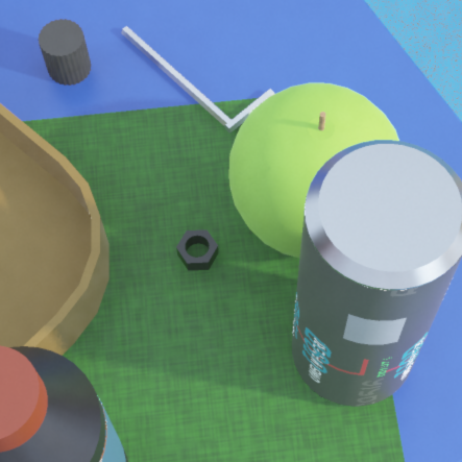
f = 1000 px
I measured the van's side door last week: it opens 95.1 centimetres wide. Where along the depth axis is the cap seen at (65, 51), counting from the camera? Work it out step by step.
Physical size ≈ 2.0 cm
Edges: (44, 57), (85, 46)
Apparent size = √((85 - 44)² + (57 - 46)²) = 42 px
Distance = focal length · physical size / apparent size = 1000 · 2.0 / 42 = 47.6 cm
